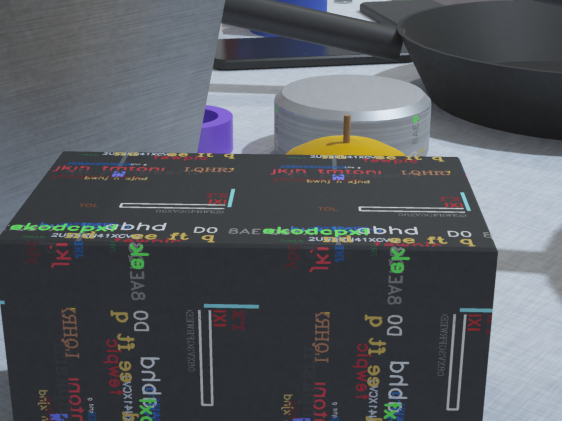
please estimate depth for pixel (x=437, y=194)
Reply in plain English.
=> It's 27.8 cm away.
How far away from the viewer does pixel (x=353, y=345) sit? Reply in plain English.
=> 25.4 cm.
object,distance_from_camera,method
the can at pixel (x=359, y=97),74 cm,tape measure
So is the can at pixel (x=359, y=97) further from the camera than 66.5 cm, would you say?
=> Yes.
